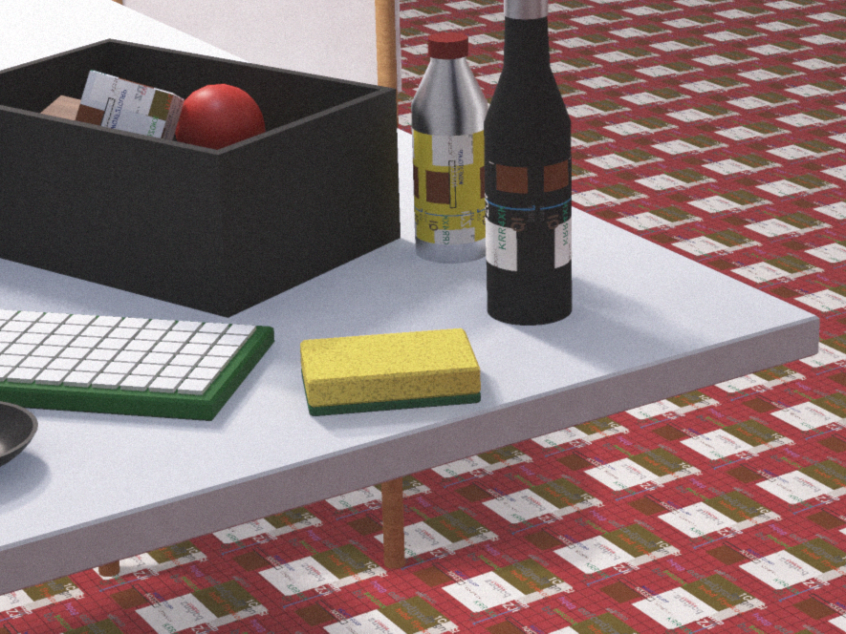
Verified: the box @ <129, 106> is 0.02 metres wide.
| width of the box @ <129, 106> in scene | 0.02 metres. |
